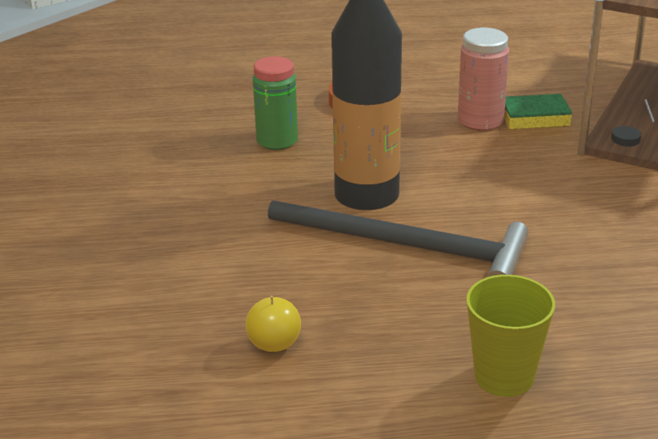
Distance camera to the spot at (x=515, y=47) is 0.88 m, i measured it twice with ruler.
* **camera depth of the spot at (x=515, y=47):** 0.88 m
